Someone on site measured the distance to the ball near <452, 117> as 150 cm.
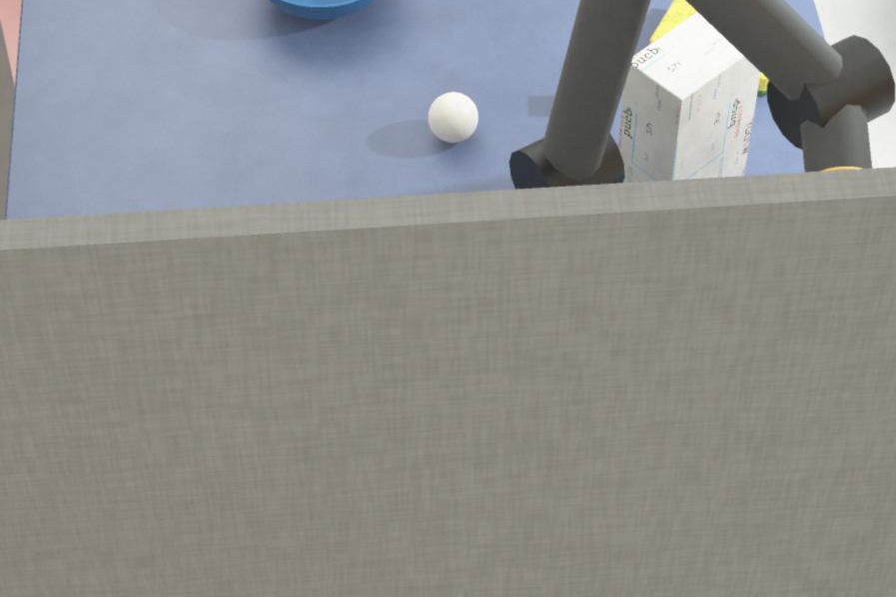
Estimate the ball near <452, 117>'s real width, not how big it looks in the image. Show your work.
Distance = 150.0 cm, as given
Edge pixels: (429, 117), (477, 117)
Size in the image = 477 − 429 = 48 px
Focal length ≈ 2080 px
Actual size = distance × size in the image ÷ focal length = 150.0 × 48 ÷ 2080 = 3.5 cm
